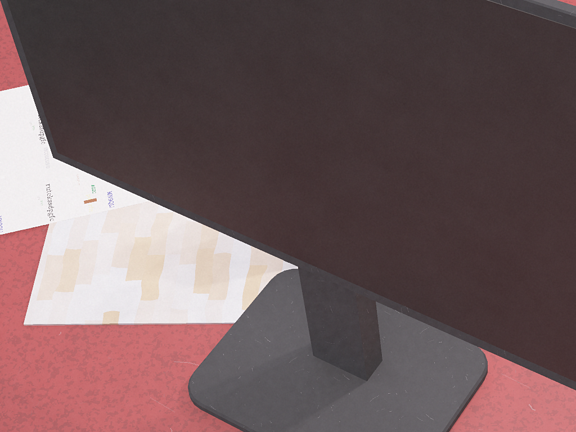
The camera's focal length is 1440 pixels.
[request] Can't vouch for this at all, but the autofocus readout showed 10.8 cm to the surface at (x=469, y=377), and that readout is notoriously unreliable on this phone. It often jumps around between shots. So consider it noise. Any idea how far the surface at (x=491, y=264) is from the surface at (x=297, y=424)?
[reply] 28.9 cm
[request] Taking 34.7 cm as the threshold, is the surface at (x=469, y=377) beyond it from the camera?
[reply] yes
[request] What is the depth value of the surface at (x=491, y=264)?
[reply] 98.7 cm
